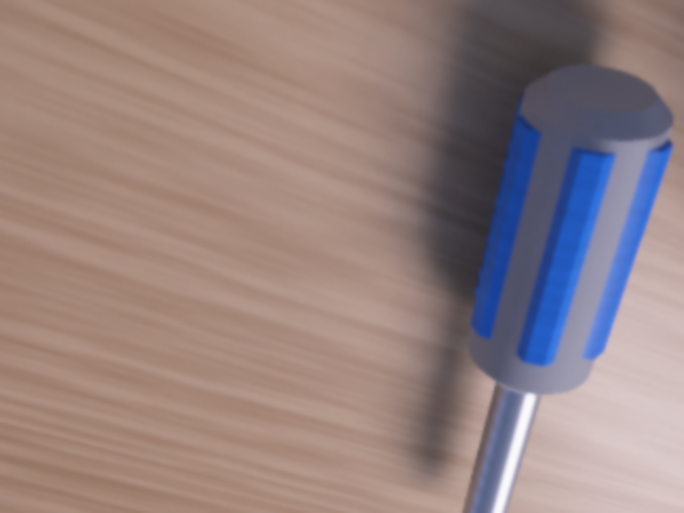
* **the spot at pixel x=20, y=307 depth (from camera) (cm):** 17.1
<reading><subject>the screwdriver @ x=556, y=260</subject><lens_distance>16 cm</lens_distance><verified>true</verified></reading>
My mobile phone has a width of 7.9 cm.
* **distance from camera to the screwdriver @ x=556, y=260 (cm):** 16
